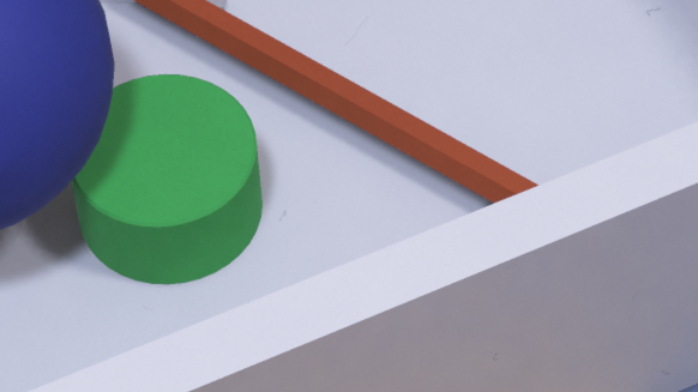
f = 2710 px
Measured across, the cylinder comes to 0.04 meters.
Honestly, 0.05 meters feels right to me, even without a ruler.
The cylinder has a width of 0.04 meters.
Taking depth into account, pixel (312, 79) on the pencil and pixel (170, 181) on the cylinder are 0.05 meters apart.
